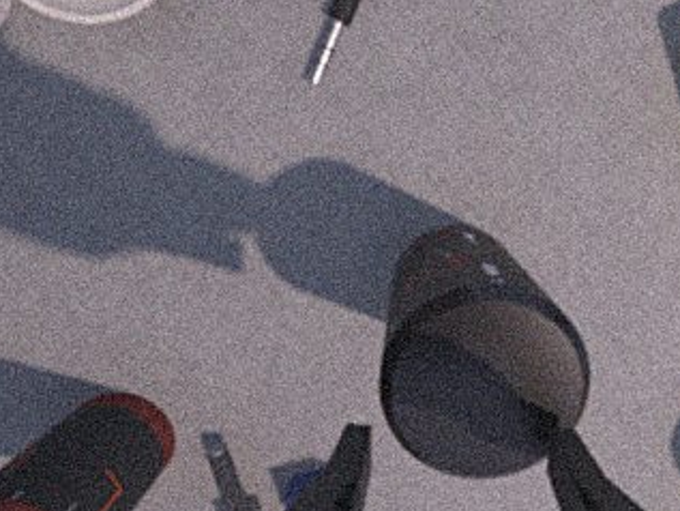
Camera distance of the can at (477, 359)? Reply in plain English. Measured from the camera, the can at (477, 359) is 147 mm away.
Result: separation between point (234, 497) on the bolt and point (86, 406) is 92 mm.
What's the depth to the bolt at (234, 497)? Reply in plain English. The z-distance from the camera to the bolt at (234, 497) is 304 mm.
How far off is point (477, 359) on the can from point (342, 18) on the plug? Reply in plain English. A straight line from point (342, 18) on the plug to point (477, 359) on the can would be 174 mm long.
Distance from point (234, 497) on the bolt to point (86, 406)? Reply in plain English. The 3D distance between point (234, 497) on the bolt and point (86, 406) comes to 92 mm.
